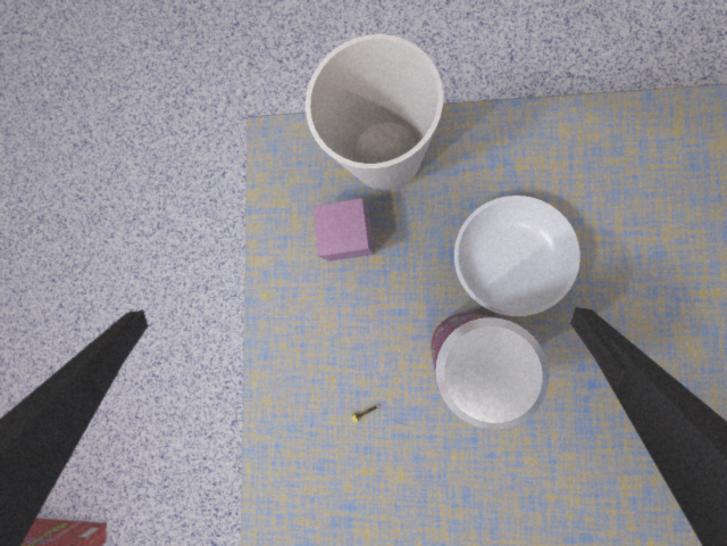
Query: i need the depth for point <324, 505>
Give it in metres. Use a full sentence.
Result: Relative to the camera, point <324, 505> sits at a depth of 0.342 meters.
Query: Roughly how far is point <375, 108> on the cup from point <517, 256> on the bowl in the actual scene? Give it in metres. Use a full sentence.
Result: Measured point to point, point <375, 108> on the cup and point <517, 256> on the bowl are 0.158 meters apart.
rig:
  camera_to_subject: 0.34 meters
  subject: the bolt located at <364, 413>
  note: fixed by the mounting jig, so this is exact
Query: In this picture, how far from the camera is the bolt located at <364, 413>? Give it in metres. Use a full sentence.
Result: Relative to the camera, the bolt located at <364, 413> sits at a depth of 0.34 meters.
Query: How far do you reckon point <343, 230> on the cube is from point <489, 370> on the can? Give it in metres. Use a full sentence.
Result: The vector from point <343, 230> on the cube to point <489, 370> on the can has a length of 0.157 meters.
